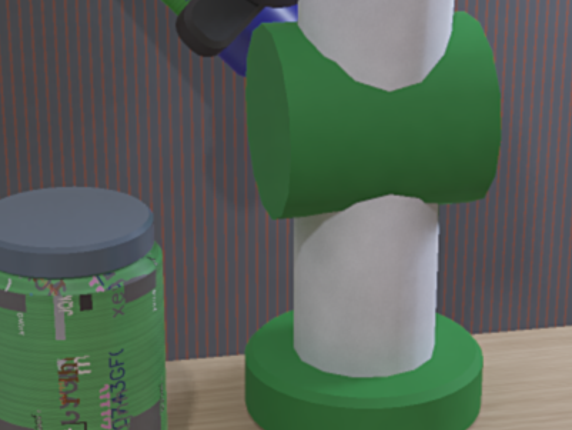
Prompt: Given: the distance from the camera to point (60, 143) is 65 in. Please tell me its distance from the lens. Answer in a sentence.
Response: That's 65 in.

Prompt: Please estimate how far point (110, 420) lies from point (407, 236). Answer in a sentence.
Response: I get 9.7 in.

